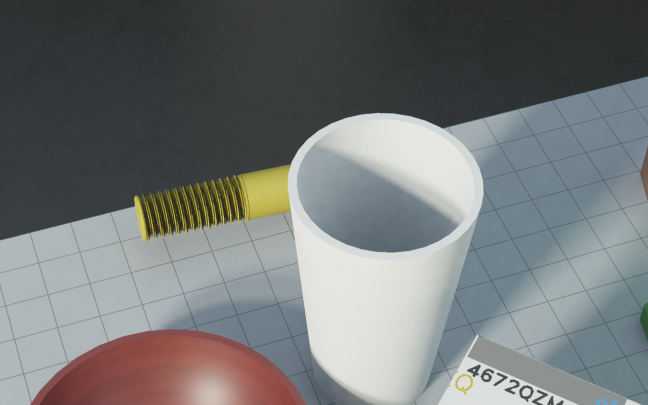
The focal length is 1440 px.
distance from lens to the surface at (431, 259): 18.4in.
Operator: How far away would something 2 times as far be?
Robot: That comes to 36.8in.
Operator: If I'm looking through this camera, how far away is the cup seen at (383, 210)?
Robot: The camera is 21in from the cup seen at (383, 210).
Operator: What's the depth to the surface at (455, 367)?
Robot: It's 22.2in away.
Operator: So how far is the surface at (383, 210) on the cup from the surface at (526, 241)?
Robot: It comes to 3.9in.
